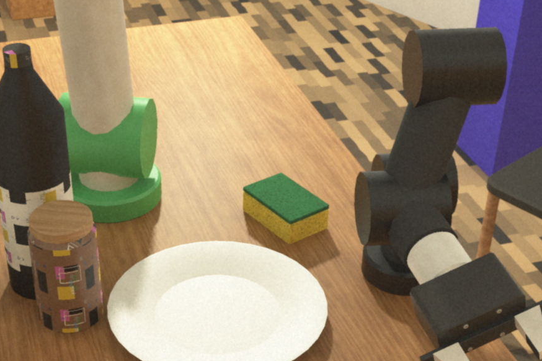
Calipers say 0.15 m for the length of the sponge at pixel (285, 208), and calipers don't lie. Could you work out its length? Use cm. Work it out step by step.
Real span = 15.0 cm (from the question)
So the length is 15.0 cm.
